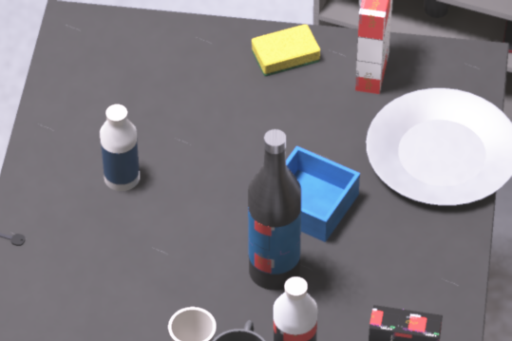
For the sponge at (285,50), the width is 0.07 m.
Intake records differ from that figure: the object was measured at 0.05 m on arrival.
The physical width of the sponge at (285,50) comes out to 0.05 m.
